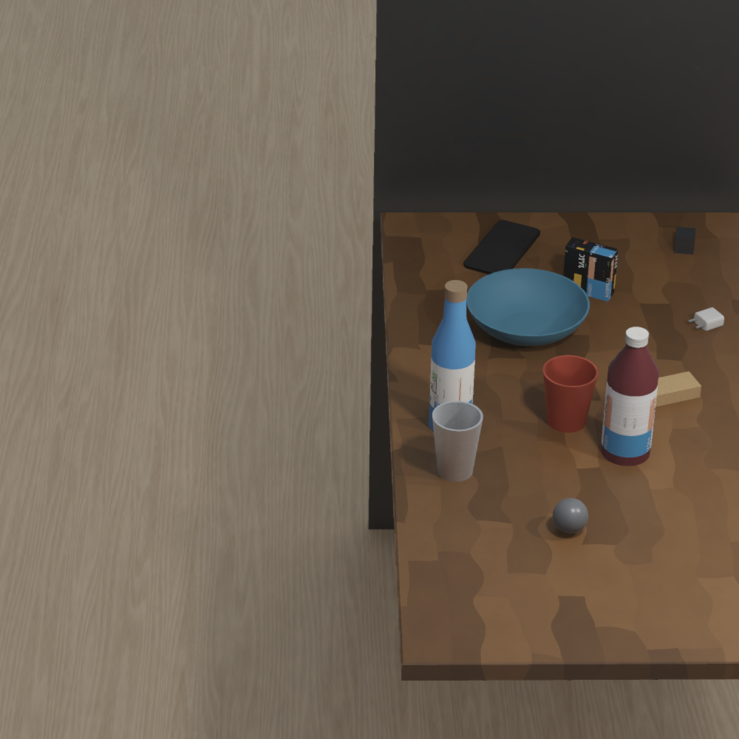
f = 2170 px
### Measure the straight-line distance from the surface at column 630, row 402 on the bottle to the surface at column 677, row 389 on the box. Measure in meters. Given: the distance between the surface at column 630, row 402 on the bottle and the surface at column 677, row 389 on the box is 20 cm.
0.2

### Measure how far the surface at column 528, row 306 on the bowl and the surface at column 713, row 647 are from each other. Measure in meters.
0.79

